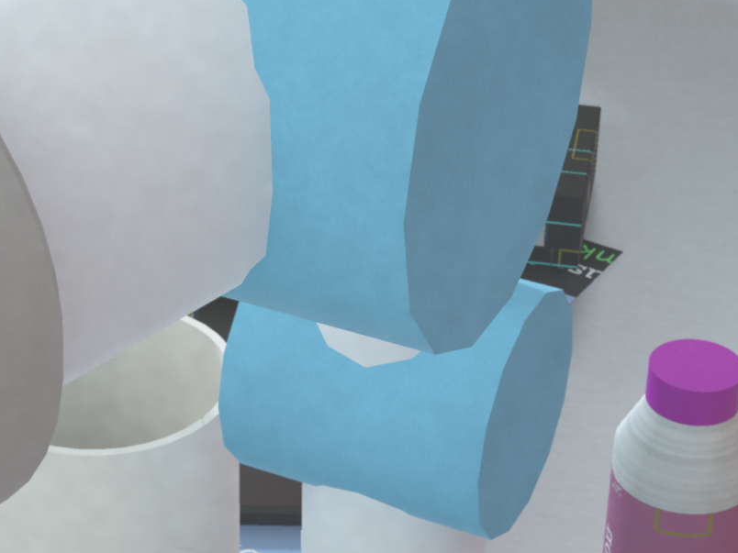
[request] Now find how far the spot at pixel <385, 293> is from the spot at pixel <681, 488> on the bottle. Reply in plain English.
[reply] Approximately 425mm.
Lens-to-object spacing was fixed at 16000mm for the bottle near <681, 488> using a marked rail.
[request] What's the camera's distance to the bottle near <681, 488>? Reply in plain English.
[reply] About 680mm, going by the photo. Is 16000mm a typo?
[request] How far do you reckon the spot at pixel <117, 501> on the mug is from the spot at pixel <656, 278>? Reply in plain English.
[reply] I'd say 357mm.
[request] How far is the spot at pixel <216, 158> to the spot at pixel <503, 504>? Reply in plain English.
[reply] I'd say 314mm.
